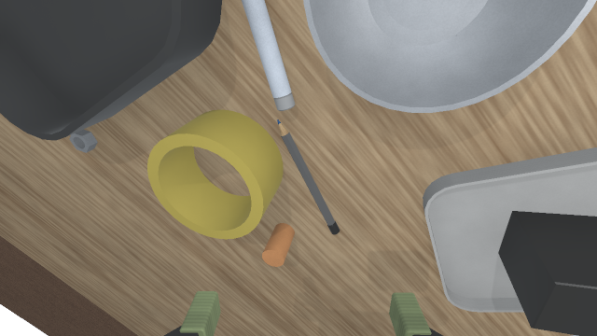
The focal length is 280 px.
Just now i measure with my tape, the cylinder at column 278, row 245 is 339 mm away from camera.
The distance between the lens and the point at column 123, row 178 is 408 mm.
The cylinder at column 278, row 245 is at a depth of 339 mm.
